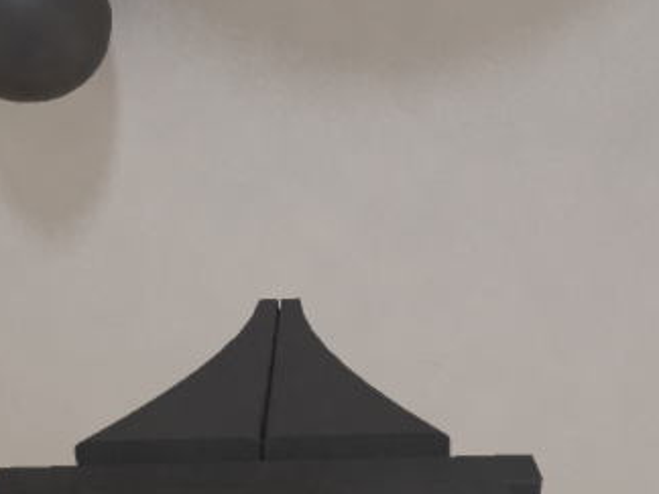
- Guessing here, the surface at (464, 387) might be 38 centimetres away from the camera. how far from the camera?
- about 27.9 centimetres
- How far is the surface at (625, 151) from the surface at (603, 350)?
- about 9.3 centimetres
